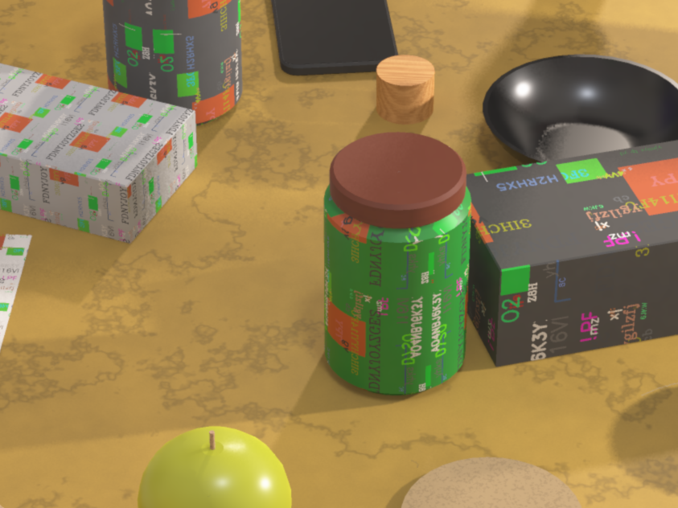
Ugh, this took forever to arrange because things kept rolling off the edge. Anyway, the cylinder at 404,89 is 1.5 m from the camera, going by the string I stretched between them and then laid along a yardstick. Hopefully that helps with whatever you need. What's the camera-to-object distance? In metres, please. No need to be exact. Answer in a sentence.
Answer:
The z-distance from the camera to the cylinder at 404,89 is 1.5 m.
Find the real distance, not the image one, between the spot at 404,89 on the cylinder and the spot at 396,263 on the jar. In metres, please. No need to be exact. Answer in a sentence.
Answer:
The segment joining the spot at 404,89 on the cylinder and the spot at 396,263 on the jar has a length of 0.3 m.
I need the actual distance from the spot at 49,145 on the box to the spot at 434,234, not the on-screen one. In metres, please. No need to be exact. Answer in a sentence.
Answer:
The vector from the spot at 49,145 on the box to the spot at 434,234 has a length of 0.3 m.
